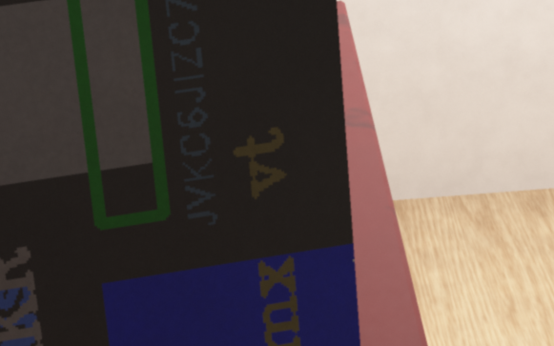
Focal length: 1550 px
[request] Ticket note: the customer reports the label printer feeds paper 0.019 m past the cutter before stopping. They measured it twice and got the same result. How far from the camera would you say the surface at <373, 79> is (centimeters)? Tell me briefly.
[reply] That's 277.3 centimetres.
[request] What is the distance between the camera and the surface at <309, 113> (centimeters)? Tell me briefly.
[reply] Looks like 18.8 centimetres.
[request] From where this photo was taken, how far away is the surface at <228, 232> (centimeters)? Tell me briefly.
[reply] It's about 19 centimetres away.
